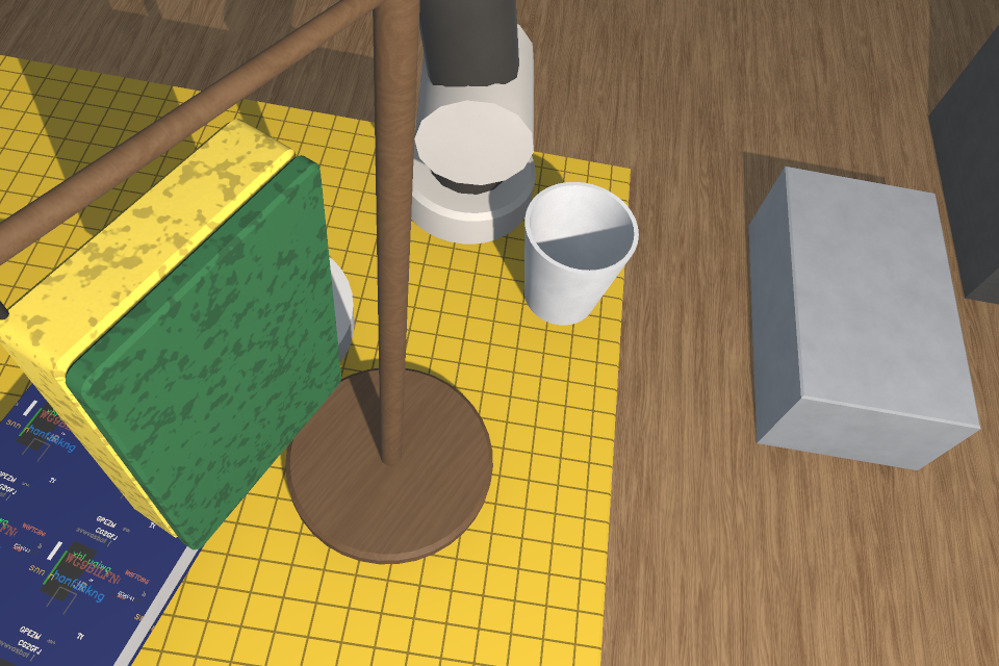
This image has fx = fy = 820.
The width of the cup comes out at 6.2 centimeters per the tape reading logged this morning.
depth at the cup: 51.5 centimeters
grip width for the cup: 6.2 centimeters
